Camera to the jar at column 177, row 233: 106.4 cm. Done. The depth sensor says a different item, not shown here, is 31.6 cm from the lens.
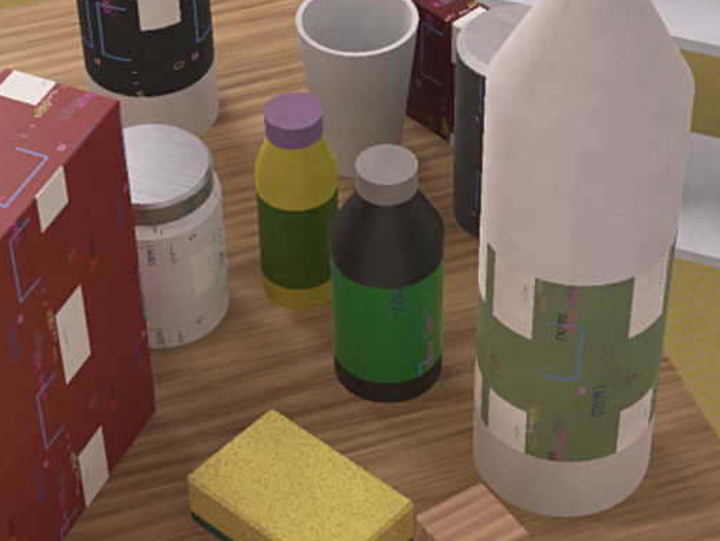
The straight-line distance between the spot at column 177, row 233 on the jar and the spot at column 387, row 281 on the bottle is 11.2 cm.
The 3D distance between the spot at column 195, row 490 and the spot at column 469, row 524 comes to 14 cm.
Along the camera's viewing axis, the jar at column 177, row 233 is 106.4 cm out.
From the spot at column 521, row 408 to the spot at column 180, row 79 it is 33.2 cm.
